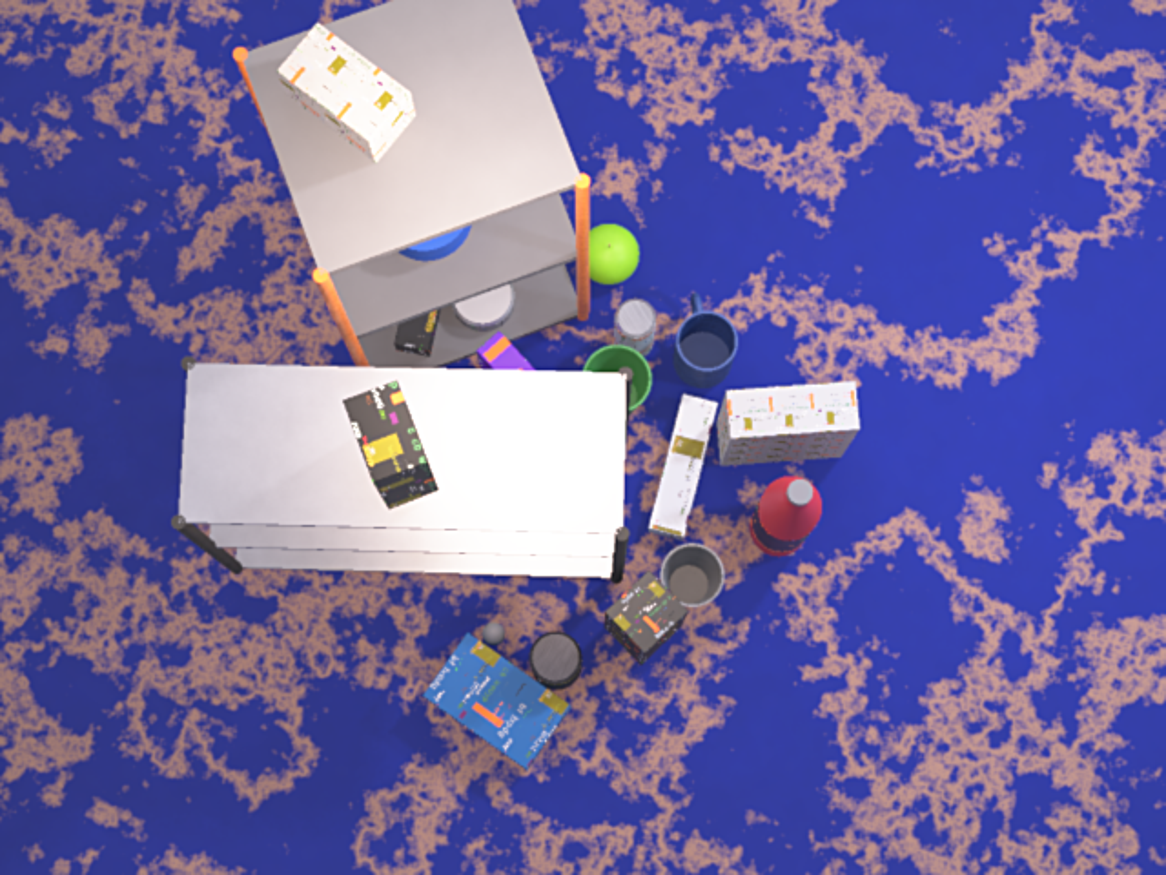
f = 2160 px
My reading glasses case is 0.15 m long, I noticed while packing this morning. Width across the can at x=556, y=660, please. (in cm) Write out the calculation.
Depth ≈ 271.0 cm
Opposite edges: (531, 660), (580, 660)
Apparent size = 580 - 531 = 49 px
Physical size = depth · apparent size / focal length = 271.0 · 49 / 2160 = 6.1 cm
